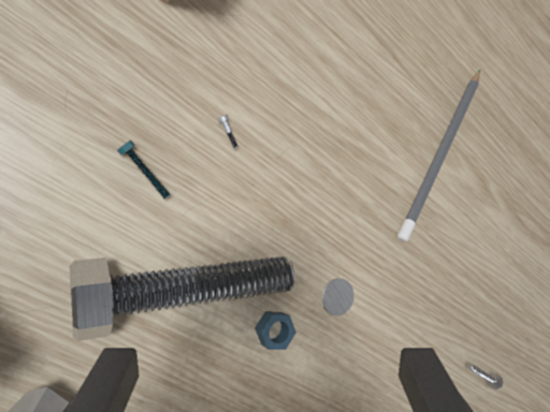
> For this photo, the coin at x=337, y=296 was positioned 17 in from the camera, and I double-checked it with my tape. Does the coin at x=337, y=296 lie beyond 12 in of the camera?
yes
